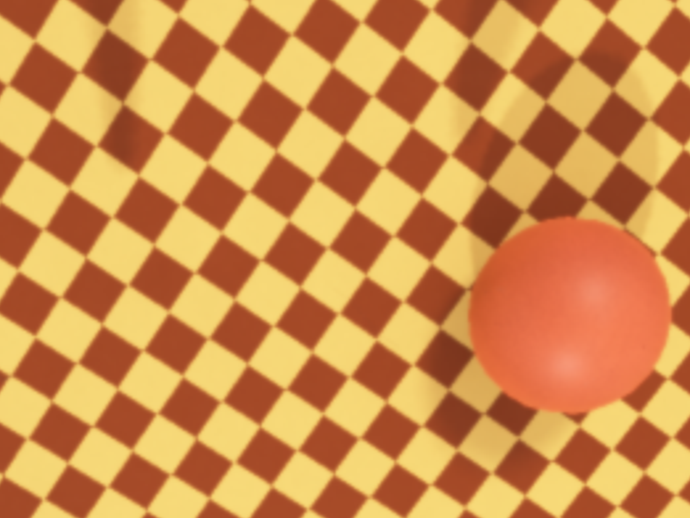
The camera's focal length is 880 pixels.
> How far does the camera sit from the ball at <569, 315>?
About 17.6cm
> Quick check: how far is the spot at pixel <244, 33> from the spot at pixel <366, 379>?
About 8.4cm
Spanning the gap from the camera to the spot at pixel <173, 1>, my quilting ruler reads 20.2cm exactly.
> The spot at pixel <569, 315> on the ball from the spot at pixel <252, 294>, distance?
About 7.4cm
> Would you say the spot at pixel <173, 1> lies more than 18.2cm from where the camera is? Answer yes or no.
Yes
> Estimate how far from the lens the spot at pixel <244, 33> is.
About 20.4cm
